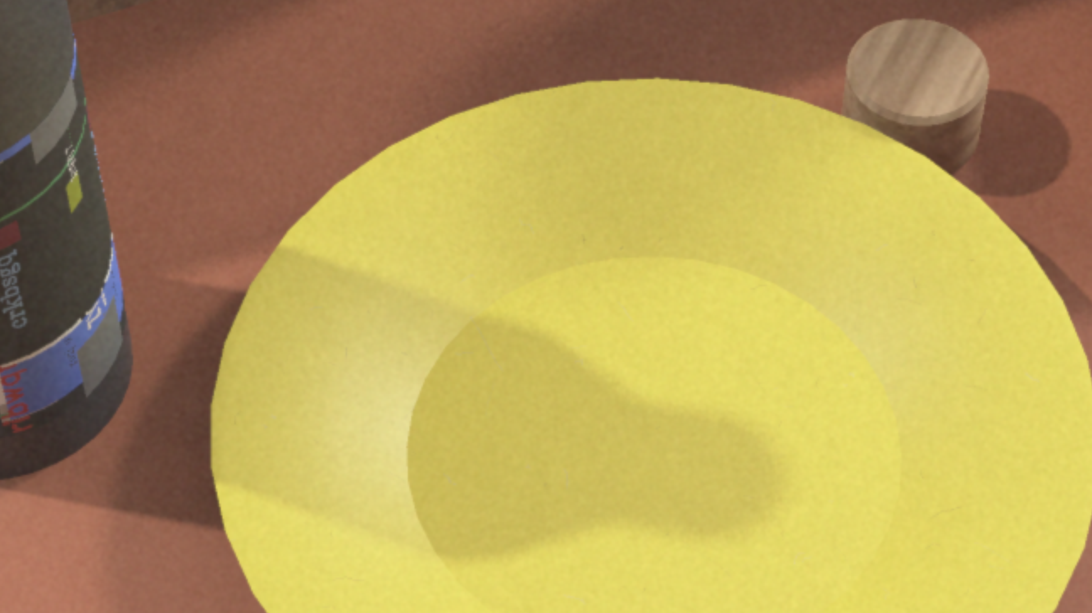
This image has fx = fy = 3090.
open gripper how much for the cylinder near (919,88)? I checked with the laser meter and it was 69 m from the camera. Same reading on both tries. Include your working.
69 m can't be right, so I'll go by the picture.
Depth ~ 69.3 cm
Opposite edges: (853, 47), (981, 117)
Size in pixels = sqrt((981 - 853)**2 + (117 - 47)**2) = 146 px
Real size = depth * size in pixels / focal length = 69.3 * 146 / 3090 = 3.3 cm
